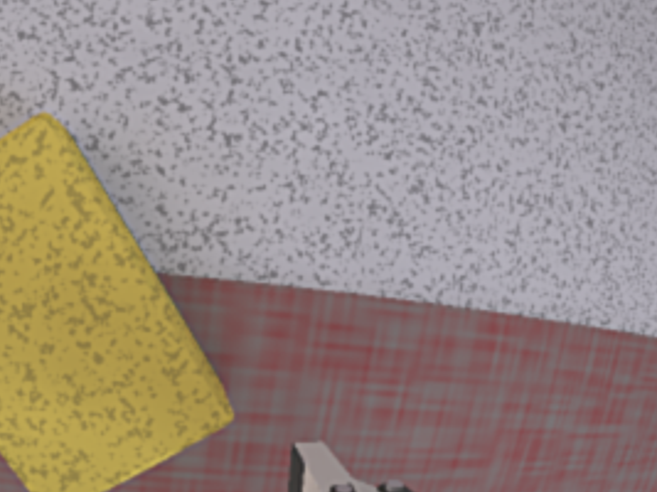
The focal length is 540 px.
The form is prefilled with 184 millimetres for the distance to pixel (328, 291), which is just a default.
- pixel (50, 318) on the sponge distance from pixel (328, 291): 95 millimetres
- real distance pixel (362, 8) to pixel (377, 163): 58 millimetres
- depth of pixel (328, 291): 190 millimetres
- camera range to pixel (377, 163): 194 millimetres
